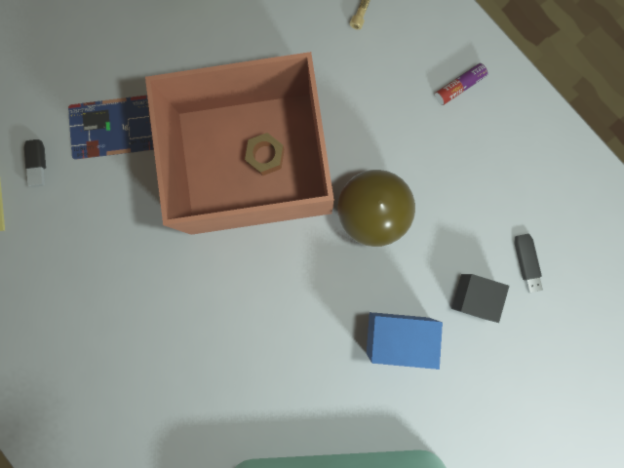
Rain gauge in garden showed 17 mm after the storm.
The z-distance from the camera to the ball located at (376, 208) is 404 mm.
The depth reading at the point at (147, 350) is 464 mm.
